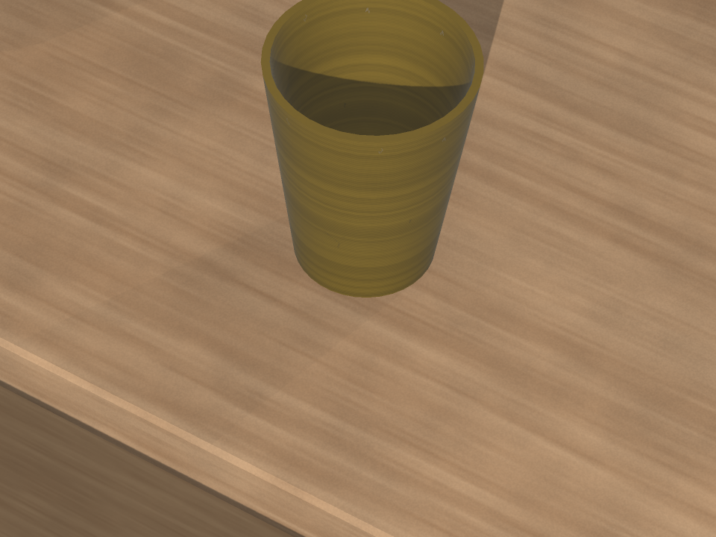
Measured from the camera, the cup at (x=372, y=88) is 803 mm away.
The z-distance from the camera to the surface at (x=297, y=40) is 773 mm.
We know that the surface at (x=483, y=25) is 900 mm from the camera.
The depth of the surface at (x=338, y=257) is 789 mm.
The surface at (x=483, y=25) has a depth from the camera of 900 mm.
